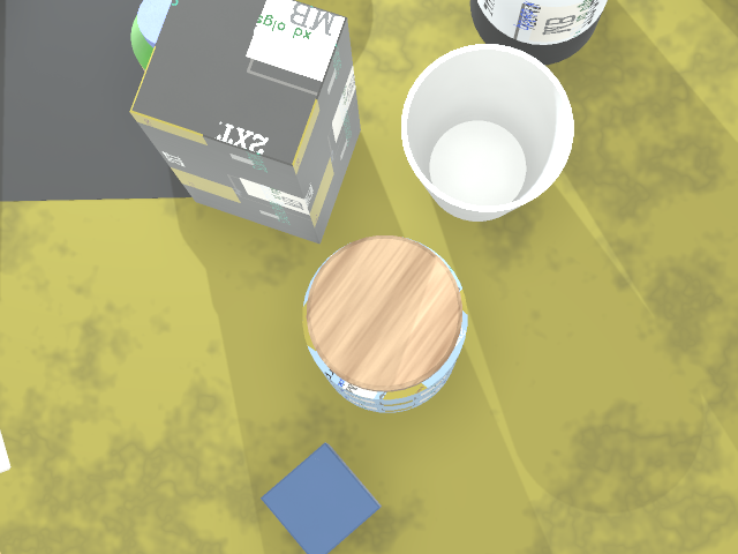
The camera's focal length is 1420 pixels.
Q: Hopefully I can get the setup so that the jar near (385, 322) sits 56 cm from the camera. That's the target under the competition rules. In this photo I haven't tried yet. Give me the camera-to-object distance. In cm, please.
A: 65.2 centimetres
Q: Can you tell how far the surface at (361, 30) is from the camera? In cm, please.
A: 82.6 centimetres
